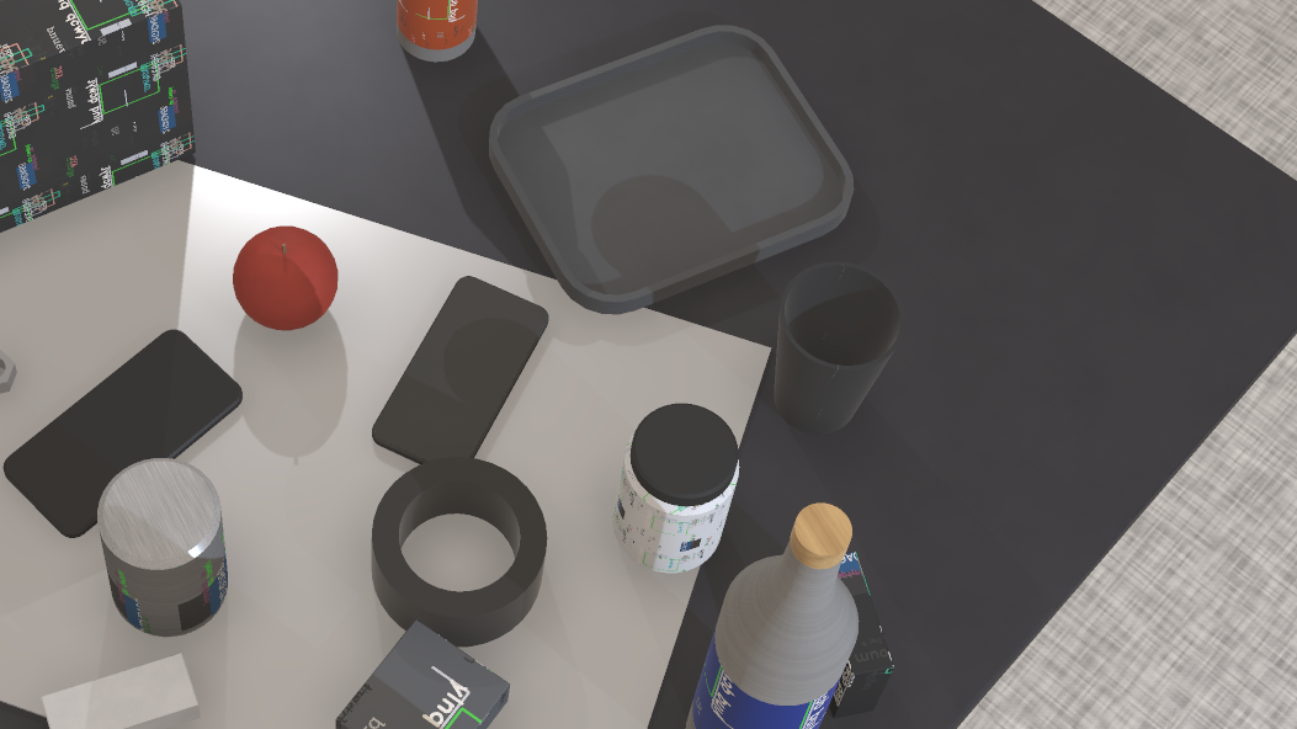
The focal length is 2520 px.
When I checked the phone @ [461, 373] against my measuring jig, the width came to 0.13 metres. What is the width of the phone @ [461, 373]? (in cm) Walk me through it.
Physical size = 13.0 cm (as stated)
No estimate is needed, so the answer is 13.0 cm.
